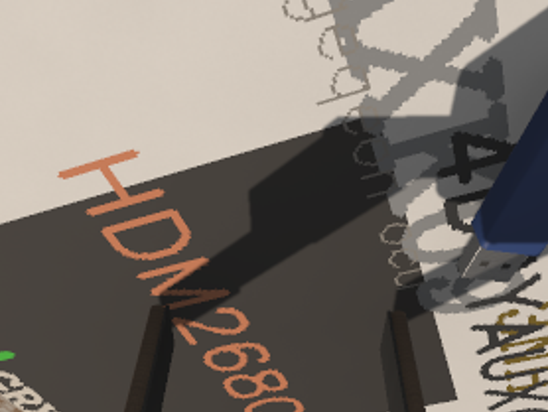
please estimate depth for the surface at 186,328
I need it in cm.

15.6 cm.

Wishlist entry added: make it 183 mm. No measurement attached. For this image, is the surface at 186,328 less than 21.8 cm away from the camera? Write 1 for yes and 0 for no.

1

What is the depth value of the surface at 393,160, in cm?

11.7 cm.

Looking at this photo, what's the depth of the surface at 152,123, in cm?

11 cm.

